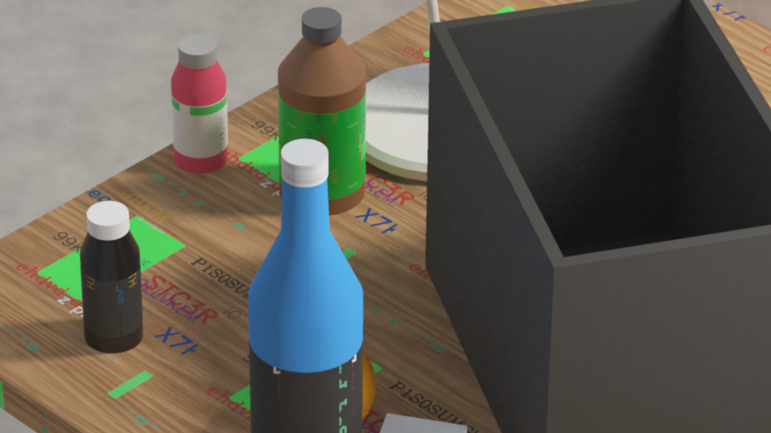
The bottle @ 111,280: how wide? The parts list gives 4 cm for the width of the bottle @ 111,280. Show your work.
Actual size ≈ 4.0 cm (from the question)
Answer: 4.0 cm
